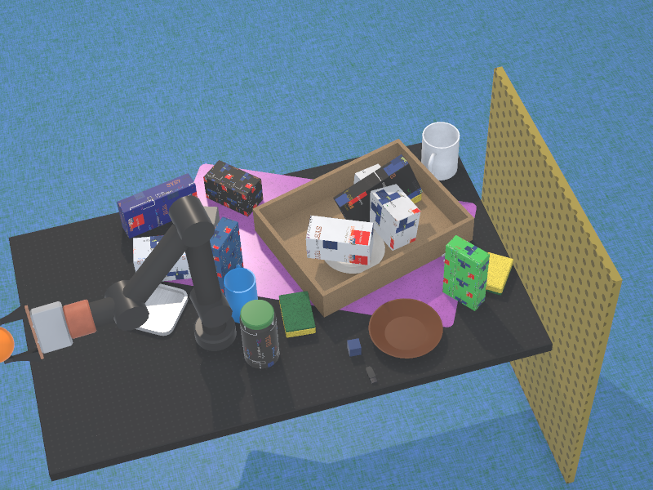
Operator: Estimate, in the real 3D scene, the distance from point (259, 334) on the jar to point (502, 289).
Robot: 0.56 m
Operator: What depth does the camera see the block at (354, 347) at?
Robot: 2.71 m
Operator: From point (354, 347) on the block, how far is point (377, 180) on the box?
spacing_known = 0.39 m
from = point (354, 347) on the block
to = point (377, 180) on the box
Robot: 0.39 m
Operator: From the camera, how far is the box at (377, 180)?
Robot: 2.86 m
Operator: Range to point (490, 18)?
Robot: 4.43 m
